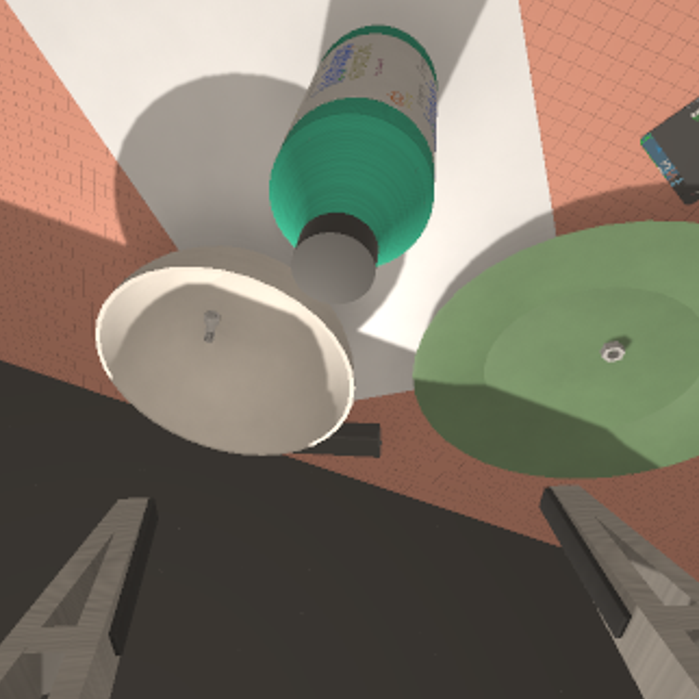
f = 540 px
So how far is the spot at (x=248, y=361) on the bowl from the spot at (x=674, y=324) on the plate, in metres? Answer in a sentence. It comes to 0.31 m.
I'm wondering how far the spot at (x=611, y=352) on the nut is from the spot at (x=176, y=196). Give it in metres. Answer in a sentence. I'd say 0.324 m.
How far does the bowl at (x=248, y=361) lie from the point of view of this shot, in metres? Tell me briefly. Somewhere near 0.451 m.
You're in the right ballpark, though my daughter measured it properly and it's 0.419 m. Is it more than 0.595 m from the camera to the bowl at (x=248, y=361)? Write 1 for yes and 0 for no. 0
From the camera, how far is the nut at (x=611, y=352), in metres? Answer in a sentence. That's 0.38 m.
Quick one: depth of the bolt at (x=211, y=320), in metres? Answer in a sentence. The depth is 0.381 m.
